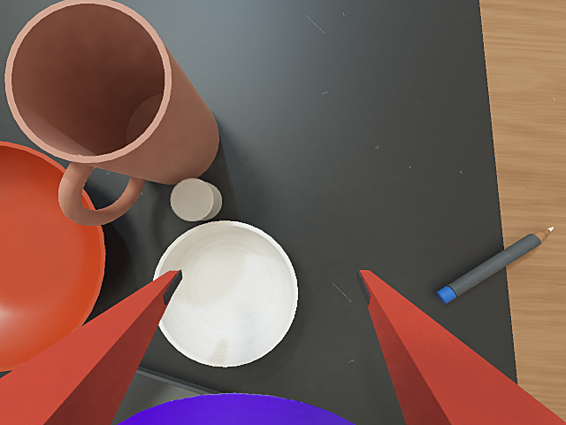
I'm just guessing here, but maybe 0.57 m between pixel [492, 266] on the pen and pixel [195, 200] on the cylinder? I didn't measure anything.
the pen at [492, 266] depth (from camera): 0.231 m
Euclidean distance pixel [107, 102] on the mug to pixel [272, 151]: 0.122 m
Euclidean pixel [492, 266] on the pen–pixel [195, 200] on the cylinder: 0.233 m
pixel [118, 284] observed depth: 0.239 m
